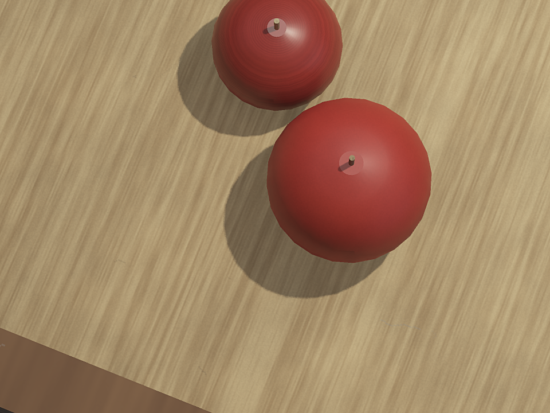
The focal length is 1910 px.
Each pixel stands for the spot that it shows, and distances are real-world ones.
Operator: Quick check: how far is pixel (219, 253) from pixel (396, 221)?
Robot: 9.8 centimetres
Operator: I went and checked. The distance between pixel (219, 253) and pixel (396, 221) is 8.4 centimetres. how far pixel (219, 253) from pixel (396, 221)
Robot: 8.4 centimetres
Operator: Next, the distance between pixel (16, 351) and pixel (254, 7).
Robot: 32.2 centimetres
